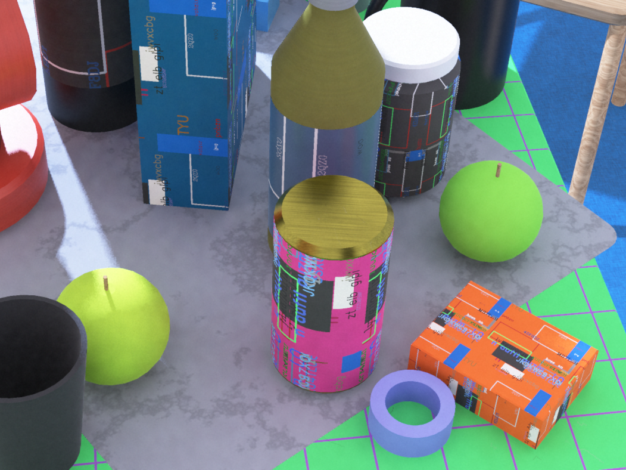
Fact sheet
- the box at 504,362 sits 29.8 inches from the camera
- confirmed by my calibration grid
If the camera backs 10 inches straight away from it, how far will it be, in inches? 39.8 inches
